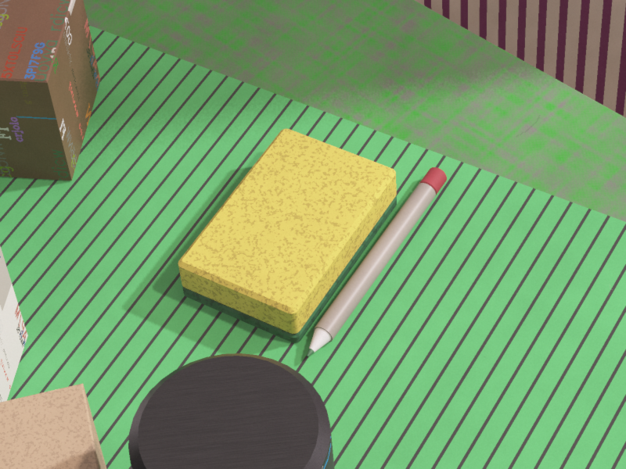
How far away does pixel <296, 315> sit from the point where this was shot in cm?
approx. 79.6 centimetres
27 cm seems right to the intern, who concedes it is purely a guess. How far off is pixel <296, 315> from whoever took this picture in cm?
approx. 79.6 centimetres
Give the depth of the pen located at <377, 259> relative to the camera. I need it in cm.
approx. 82.8 centimetres
